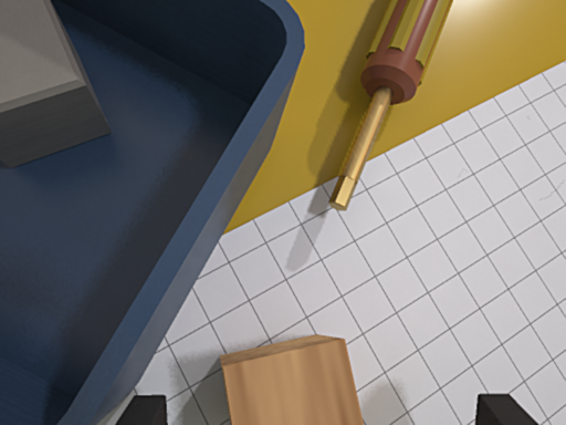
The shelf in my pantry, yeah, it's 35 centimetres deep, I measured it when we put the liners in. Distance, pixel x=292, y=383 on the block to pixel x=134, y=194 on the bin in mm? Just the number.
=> 76
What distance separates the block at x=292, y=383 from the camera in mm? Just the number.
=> 100
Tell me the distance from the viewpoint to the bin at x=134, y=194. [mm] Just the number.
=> 133
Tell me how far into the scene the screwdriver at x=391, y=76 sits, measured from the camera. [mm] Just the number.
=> 140
